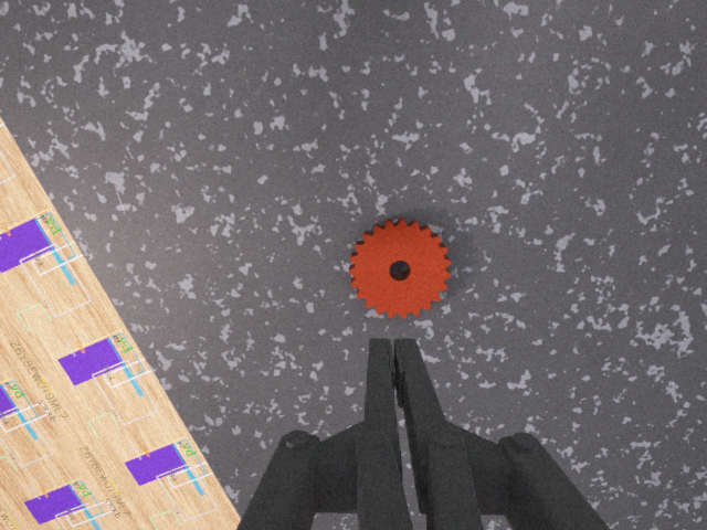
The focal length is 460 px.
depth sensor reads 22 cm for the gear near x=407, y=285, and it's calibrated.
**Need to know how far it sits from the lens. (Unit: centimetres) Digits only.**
22

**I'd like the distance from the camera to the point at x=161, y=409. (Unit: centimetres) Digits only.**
112.3

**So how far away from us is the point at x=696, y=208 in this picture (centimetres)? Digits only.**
21.7

